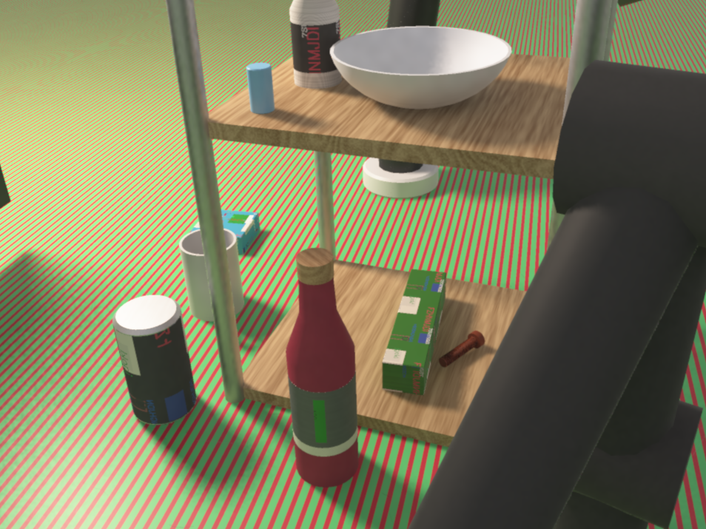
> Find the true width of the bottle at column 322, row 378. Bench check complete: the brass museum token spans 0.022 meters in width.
0.057 meters
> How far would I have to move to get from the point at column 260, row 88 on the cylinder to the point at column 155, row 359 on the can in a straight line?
0.281 meters
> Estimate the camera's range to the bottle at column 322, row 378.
0.609 meters
